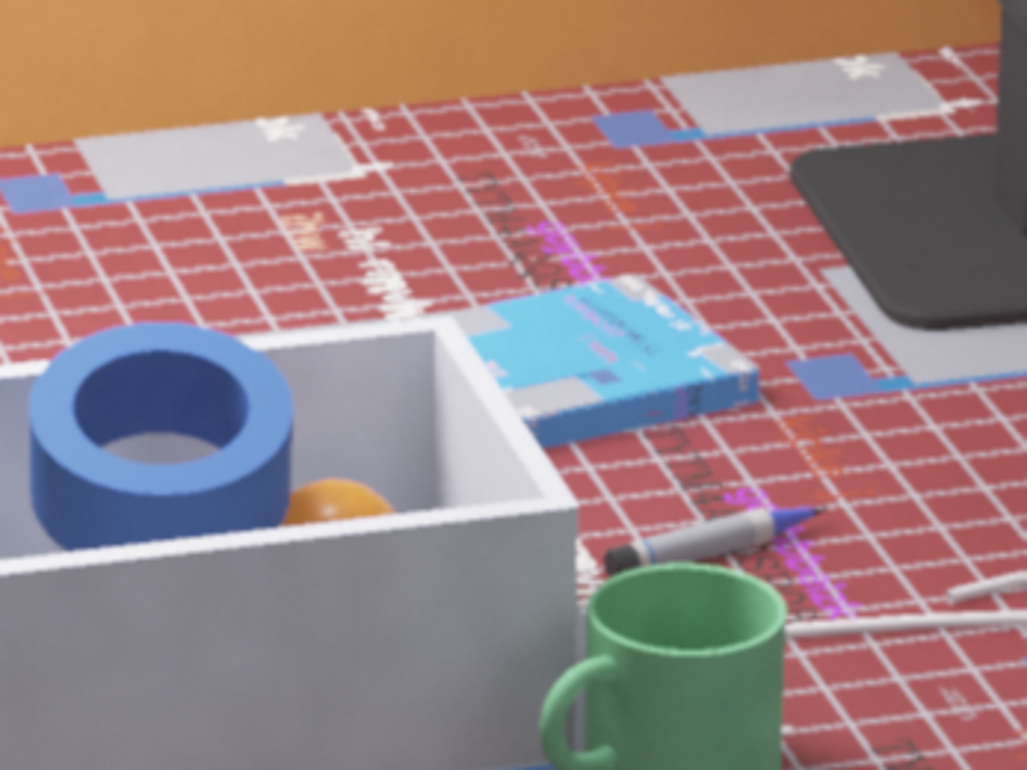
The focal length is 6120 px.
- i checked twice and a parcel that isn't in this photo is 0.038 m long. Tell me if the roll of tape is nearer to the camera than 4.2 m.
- yep
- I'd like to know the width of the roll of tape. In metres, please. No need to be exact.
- roughly 0.1 m
